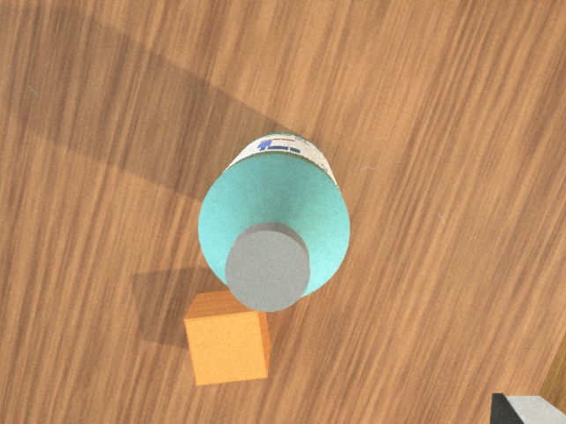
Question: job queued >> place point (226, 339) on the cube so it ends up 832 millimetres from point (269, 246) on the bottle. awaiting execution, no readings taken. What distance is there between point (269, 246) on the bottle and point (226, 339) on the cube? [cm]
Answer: 17.9 centimetres

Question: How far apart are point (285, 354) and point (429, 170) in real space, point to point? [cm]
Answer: 17 centimetres

